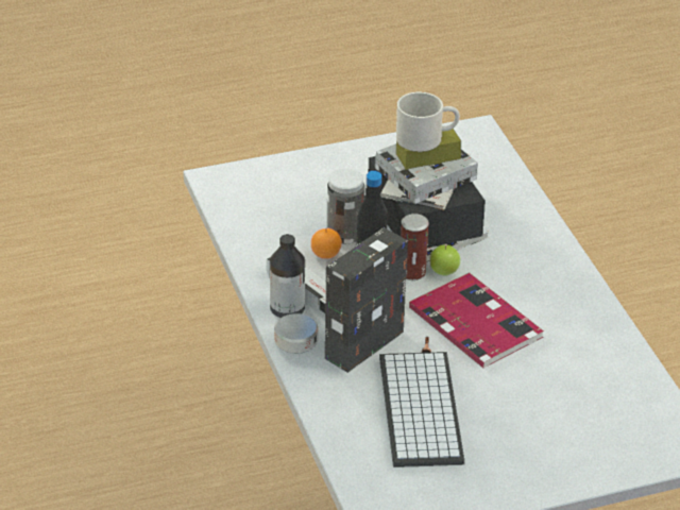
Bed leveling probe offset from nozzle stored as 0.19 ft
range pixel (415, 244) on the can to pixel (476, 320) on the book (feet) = 0.6
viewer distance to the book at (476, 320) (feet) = 13.6
